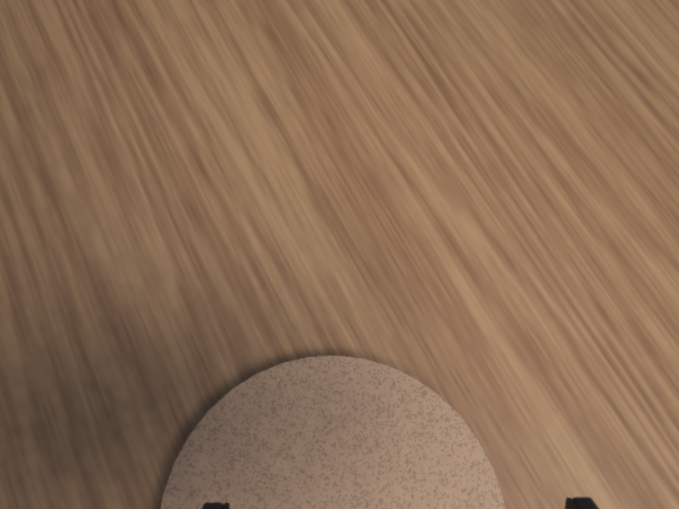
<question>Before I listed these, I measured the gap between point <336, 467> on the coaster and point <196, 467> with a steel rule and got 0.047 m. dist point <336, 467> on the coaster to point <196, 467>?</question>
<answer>0.047 m</answer>
